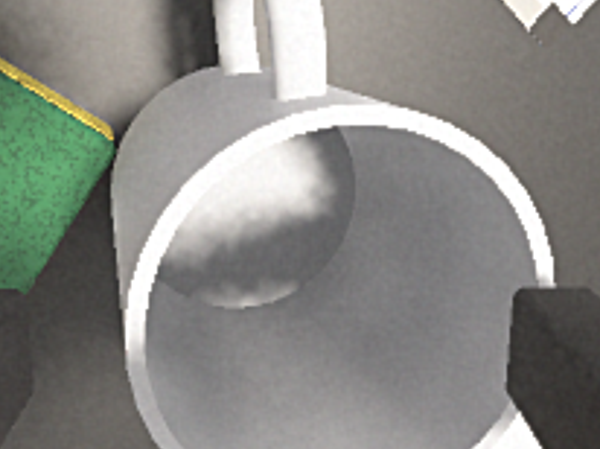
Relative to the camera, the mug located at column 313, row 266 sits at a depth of 26cm.
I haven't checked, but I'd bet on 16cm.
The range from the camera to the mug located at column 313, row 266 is 26cm.
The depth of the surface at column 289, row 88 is 15cm.
